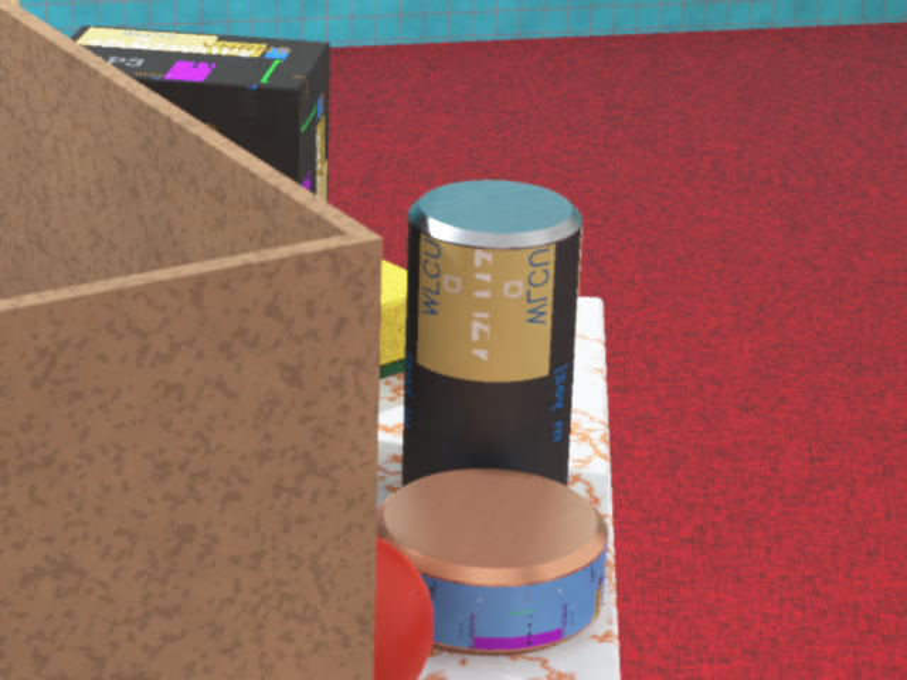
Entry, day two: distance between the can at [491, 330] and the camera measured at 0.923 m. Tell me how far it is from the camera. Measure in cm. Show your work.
Depth = 92.3 cm (as stated)
So the depth is 92.3 cm.
